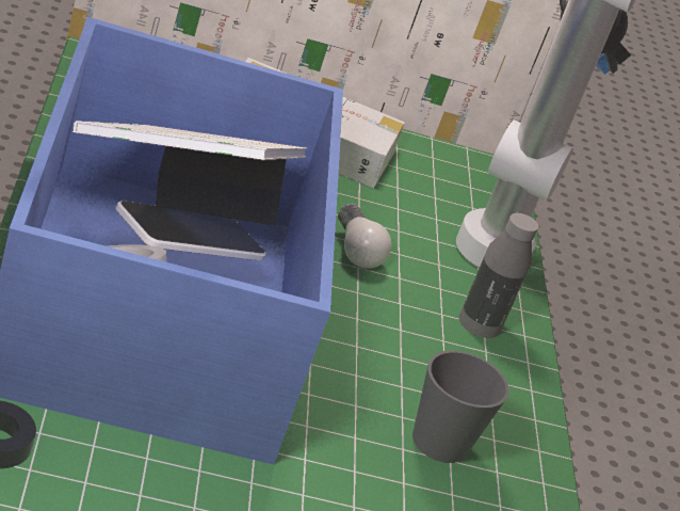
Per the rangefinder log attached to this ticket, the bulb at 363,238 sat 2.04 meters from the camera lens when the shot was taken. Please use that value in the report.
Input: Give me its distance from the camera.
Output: 2.04 meters
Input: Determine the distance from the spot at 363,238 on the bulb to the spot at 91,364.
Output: approx. 0.51 meters
